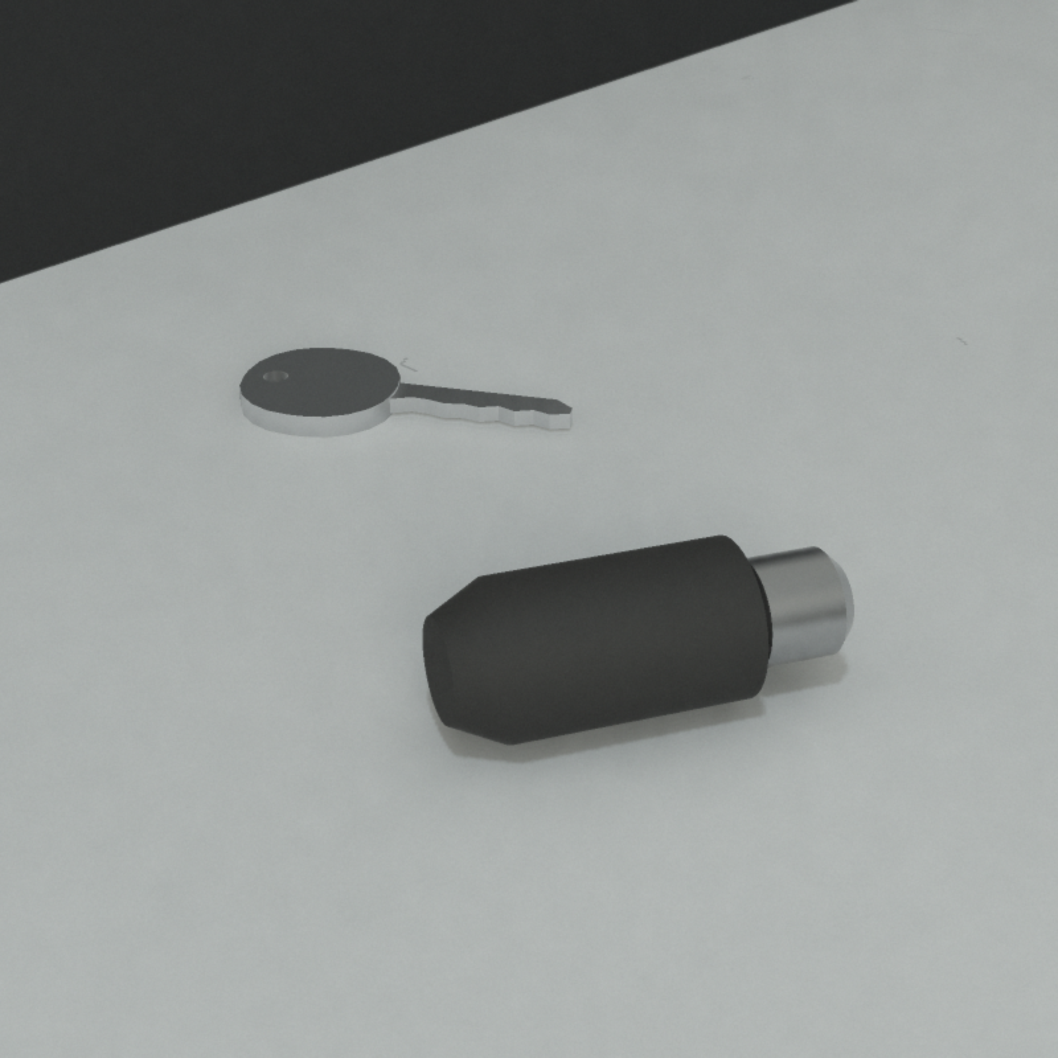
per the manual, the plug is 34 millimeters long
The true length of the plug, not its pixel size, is 34 millimeters.
